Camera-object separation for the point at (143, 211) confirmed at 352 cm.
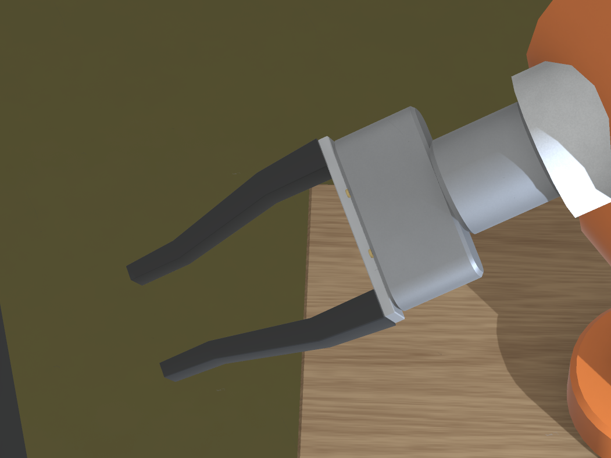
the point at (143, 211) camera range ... 352 cm.
